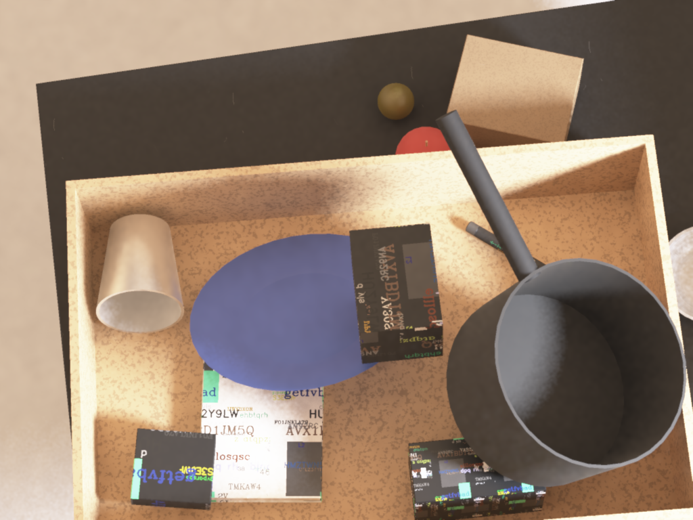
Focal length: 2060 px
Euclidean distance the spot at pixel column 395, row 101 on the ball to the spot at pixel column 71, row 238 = 0.4 m.
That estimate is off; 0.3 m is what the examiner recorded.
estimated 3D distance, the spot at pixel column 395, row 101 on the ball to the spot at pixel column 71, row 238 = 0.3 m.
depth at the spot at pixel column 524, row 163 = 1.6 m.
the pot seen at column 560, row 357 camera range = 1.6 m.
